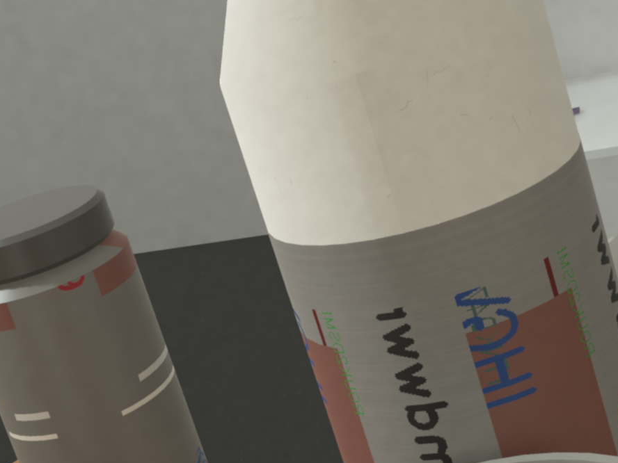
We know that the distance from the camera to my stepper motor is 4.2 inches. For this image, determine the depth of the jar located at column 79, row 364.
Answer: About 20.4 inches.
